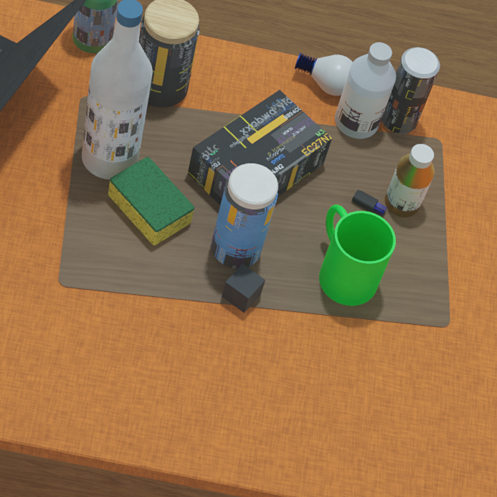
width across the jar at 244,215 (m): 0.06
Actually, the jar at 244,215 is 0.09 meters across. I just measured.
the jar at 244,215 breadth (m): 0.09
